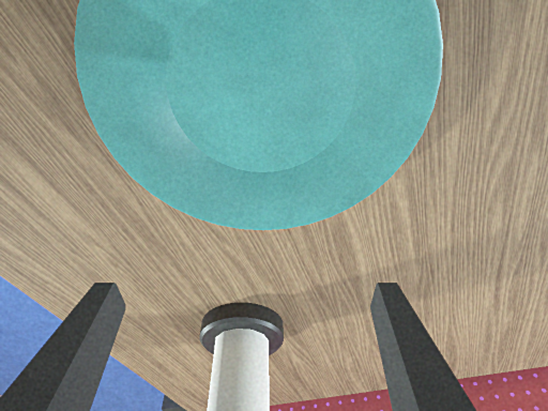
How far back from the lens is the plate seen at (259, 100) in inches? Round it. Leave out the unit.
8
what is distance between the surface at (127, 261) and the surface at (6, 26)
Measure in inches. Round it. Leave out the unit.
8
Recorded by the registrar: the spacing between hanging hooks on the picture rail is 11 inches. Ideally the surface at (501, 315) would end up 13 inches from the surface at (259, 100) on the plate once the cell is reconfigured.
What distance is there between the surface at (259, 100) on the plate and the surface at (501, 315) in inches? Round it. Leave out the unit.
14
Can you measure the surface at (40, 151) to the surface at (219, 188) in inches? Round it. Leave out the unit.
5
